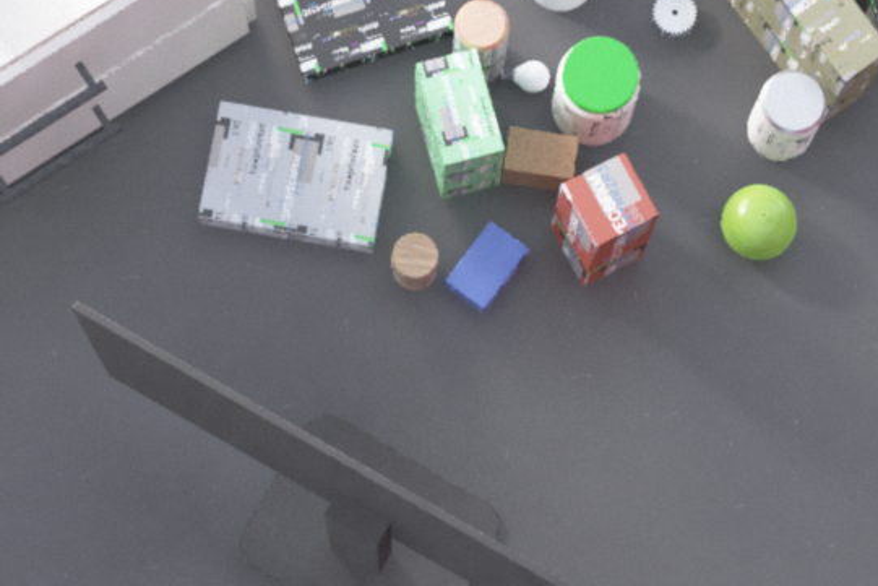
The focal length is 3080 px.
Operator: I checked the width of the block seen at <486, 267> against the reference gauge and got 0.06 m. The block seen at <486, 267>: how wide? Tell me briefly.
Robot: 0.06 m
